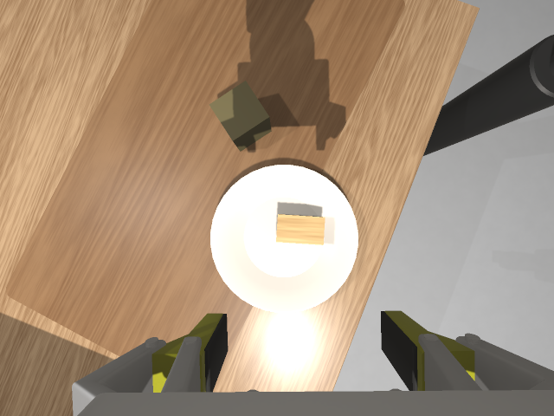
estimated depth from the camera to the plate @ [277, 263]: 351 millimeters
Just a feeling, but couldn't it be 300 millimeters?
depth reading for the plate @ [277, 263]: 351 millimeters
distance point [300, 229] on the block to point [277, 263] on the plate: 67 millimeters
